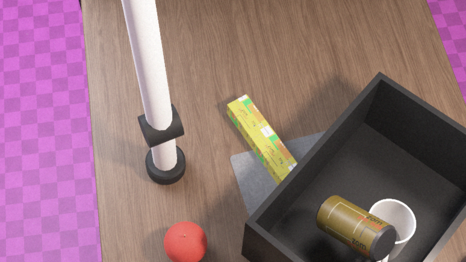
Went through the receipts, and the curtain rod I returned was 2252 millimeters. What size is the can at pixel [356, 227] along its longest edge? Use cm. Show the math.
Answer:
Depth ≈ 119.9 cm
Endpoints: (319, 207), (392, 249)
Size in the image = sqrt((392 - 319)^2 + (249 - 207)^2) = 84 px
Focal length ≈ 720 px
Physical size = depth * size in the image / focal length = 119.9 * 84 / 720 = 14.0 cm
